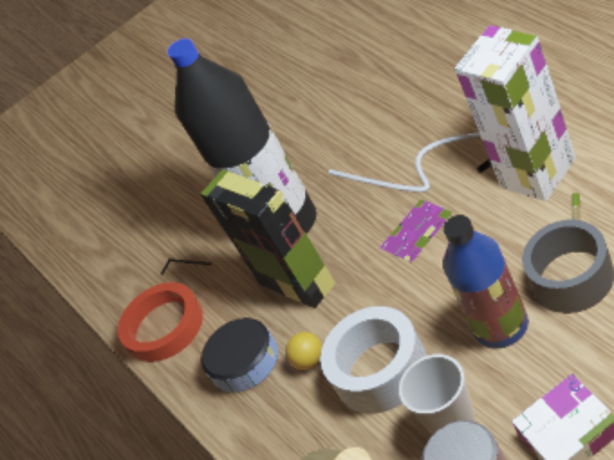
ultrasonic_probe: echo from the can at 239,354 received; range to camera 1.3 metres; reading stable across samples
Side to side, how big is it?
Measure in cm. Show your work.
Distance from the camera ≈ 130.0 cm (as stated)
Opposite edges: (208, 376), (269, 335)
Size in pixels = √((269 - 208)² + (376 - 335)²) = 73 px
Focal length ≈ 1190 px
Physical size = distance from the camera × size in pixels / focal length = 130.0 × 73 / 1190 = 8.0 cm
